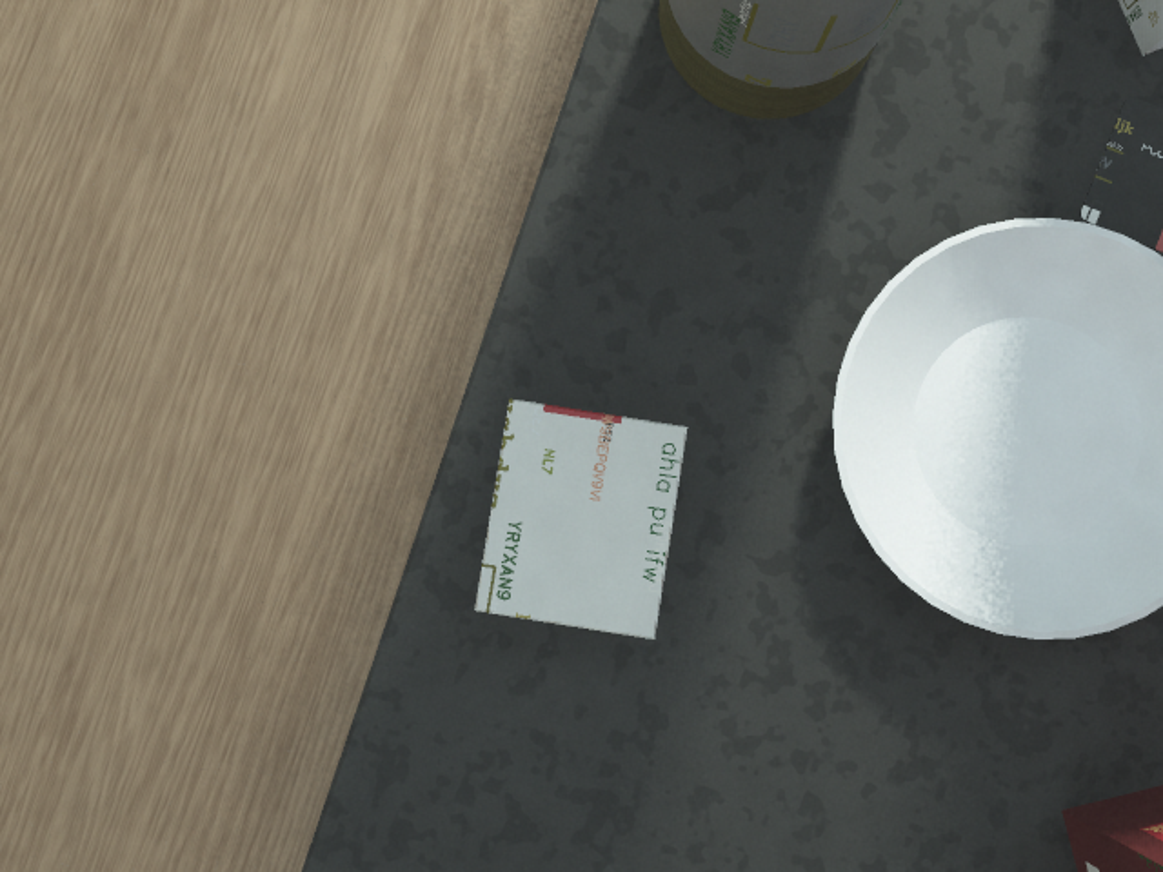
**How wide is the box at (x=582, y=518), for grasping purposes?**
~2.6 inches.

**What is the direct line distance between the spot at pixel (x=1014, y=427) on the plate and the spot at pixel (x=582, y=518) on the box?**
~6.9 inches.

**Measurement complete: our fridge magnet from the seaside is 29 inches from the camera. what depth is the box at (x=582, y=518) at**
~21 inches.

